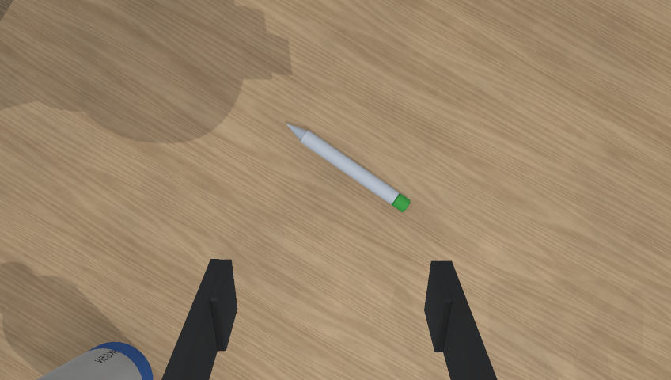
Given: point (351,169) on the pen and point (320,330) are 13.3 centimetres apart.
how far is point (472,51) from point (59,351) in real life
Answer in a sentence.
It comes to 41.8 centimetres.
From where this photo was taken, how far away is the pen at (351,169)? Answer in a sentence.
The camera is 35.2 centimetres from the pen at (351,169).
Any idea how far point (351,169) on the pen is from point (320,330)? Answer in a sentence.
The stated value is 13.3 centimetres.
